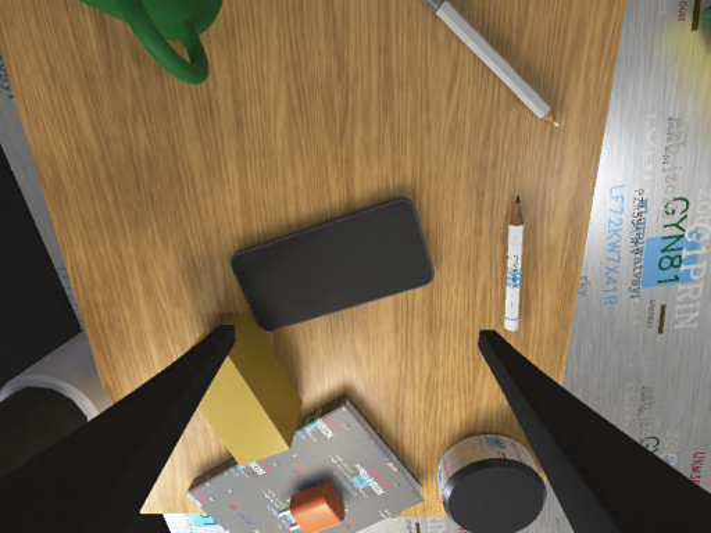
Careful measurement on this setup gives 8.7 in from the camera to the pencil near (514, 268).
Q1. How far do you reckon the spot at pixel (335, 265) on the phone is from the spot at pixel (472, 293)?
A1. 3.4 in.

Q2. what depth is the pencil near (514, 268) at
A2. 8.7 in.

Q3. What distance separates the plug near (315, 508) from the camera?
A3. 10.3 in.

